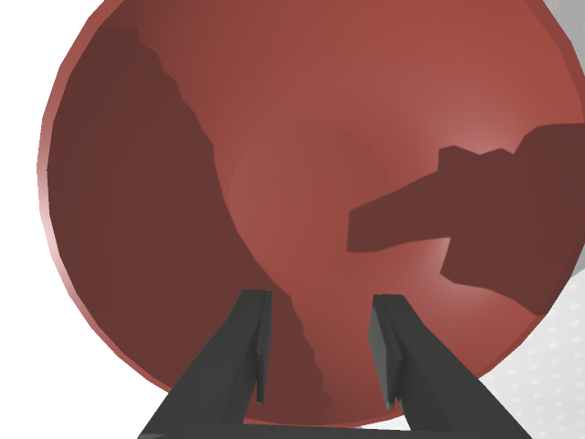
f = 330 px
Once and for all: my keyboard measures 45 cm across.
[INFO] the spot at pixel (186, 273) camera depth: 14.7 cm
